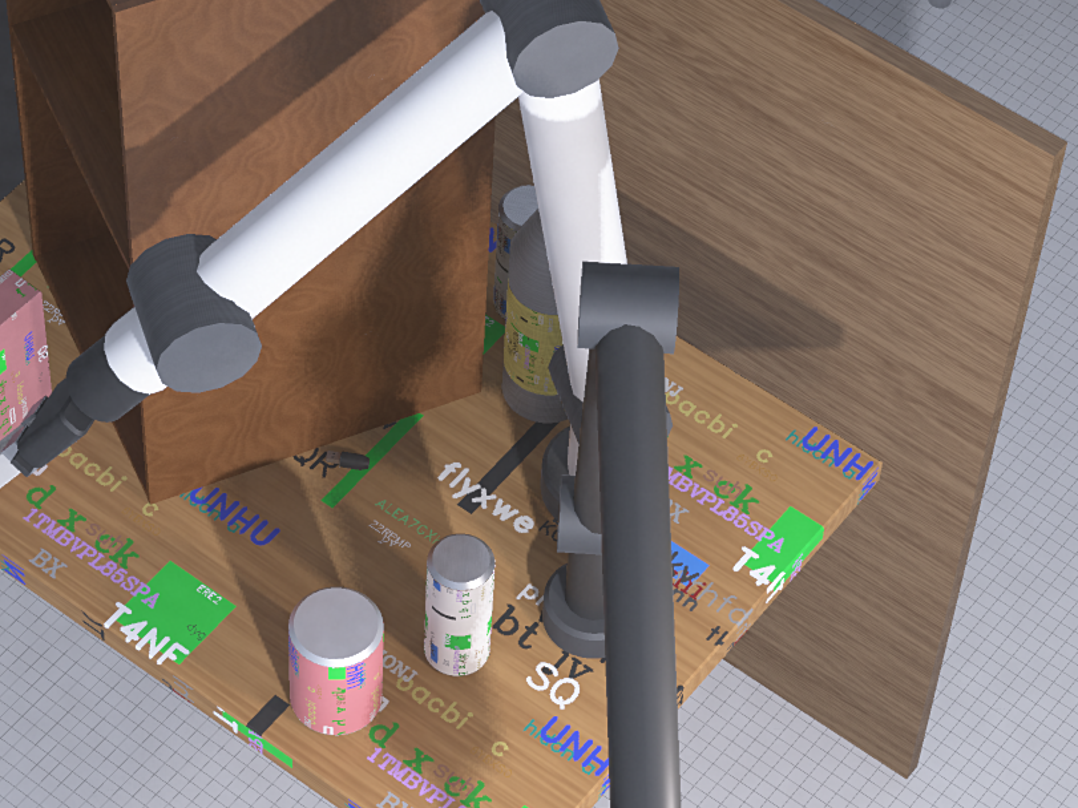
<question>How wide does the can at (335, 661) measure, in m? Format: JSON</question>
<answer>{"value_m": 0.07}</answer>
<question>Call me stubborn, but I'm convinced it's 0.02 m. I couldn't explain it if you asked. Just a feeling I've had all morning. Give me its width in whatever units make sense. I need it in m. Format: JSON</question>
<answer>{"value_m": 0.07}</answer>
